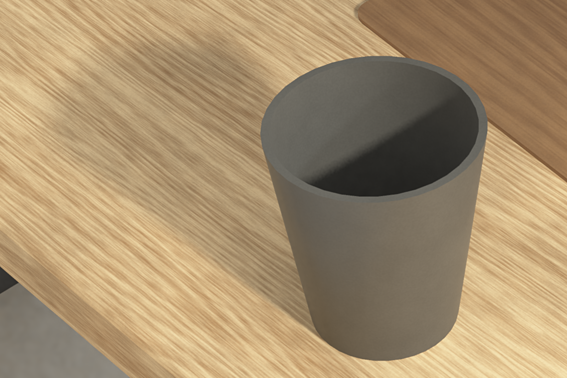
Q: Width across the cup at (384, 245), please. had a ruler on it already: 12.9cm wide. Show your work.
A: True size = 12.9 cm, as given
There's nothing to calculate: the width is 12.9 cm.
